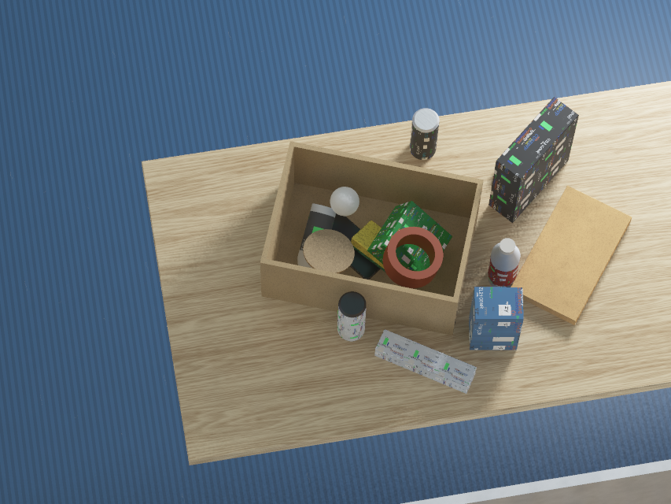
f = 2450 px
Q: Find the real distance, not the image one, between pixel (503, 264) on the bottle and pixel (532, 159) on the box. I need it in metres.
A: 0.21 m
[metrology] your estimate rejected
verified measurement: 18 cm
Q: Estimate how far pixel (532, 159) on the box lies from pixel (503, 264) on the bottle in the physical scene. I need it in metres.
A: 0.18 m
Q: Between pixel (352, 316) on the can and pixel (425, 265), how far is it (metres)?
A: 0.17 m
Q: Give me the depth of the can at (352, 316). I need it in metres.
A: 4.01 m
